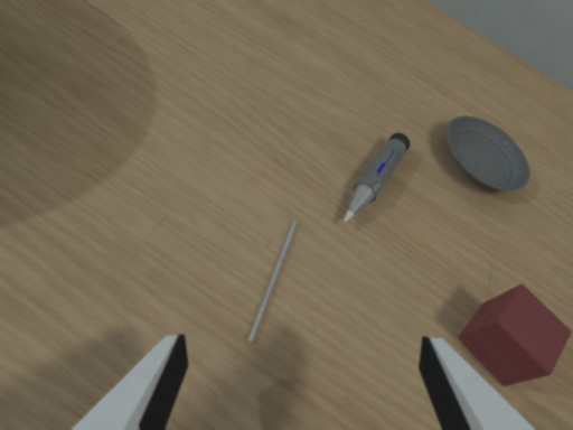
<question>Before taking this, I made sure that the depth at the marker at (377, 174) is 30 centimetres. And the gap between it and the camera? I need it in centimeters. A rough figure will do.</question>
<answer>You said it's 30 centimetres.</answer>
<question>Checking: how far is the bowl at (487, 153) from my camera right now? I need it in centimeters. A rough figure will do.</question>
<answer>It's 38 centimetres away.</answer>
